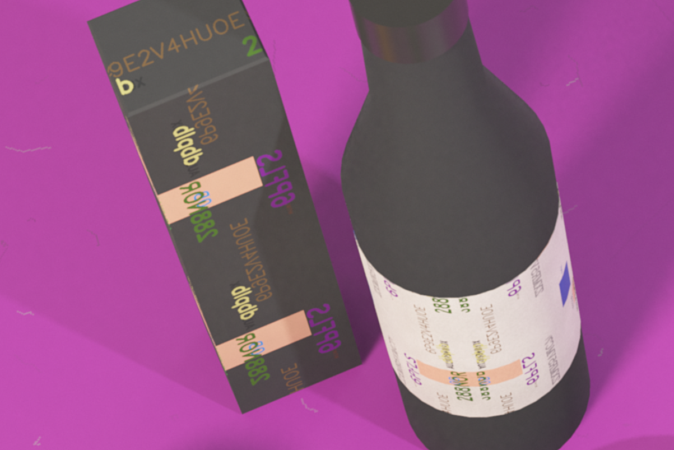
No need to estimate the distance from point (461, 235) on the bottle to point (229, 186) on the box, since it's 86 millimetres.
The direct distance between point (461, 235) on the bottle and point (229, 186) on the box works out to 86 millimetres.
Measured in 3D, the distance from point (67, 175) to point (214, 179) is 204 millimetres.
